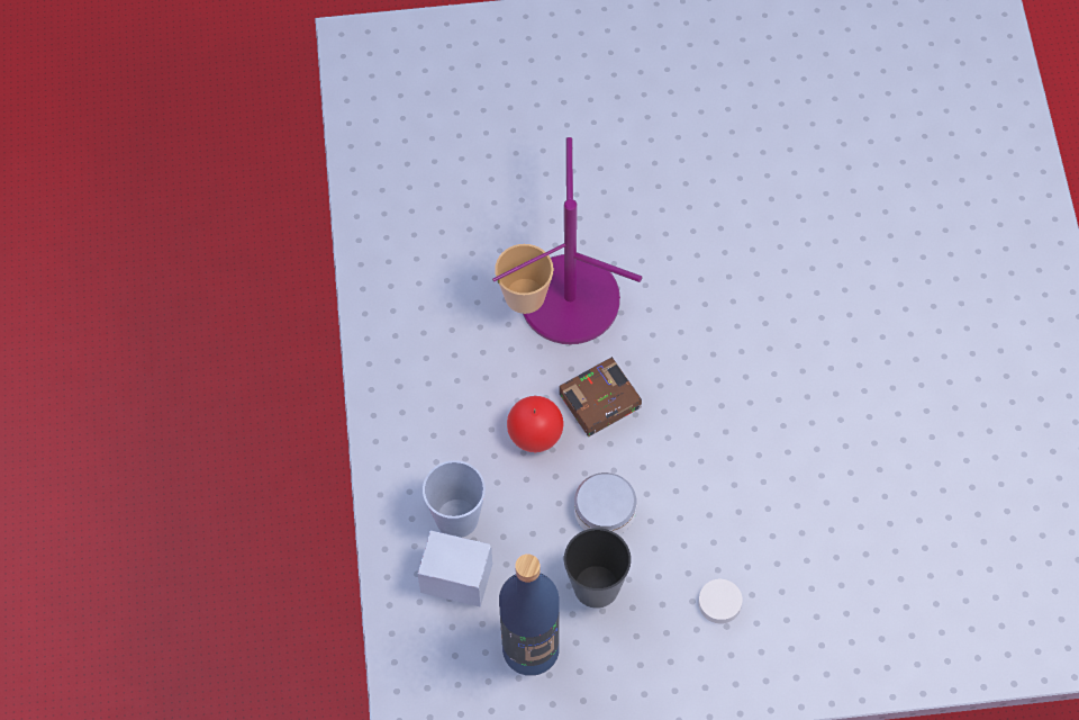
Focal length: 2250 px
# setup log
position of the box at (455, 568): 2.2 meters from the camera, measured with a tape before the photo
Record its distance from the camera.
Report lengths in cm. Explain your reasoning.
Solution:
Distance ≈ 220.0 cm (your figure)
So the depth is 220.0 cm.
